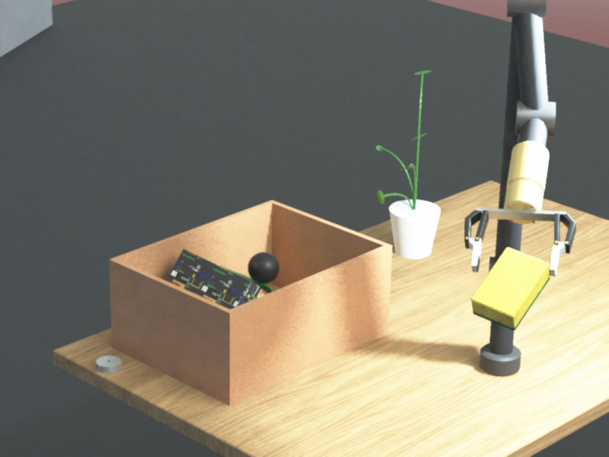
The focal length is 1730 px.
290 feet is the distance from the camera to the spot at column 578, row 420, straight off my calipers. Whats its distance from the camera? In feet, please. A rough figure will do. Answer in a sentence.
I think there's been a mix-up: it looks like 9 feet, not 290 feet.

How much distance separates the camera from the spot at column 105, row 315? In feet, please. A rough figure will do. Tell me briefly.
17 feet or so.

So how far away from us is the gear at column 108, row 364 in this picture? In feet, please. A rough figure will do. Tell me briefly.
Depth: 10 feet.

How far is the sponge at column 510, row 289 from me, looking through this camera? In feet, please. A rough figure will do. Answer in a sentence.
The sponge at column 510, row 289 sits about 8 feet away.

